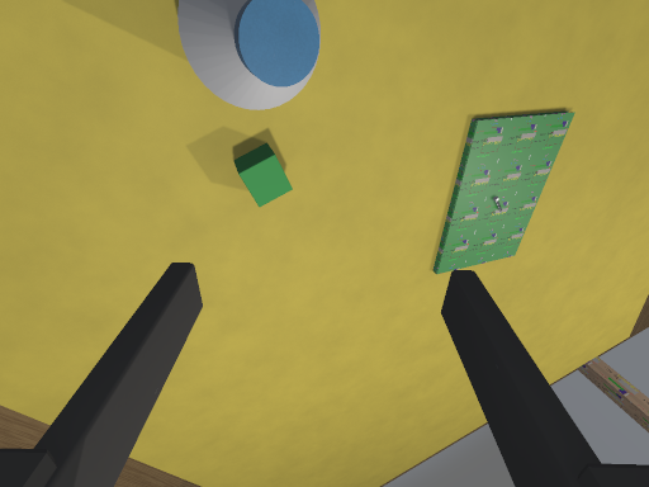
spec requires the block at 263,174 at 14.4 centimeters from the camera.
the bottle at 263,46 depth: 11.9 centimeters
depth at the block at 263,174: 29.6 centimeters
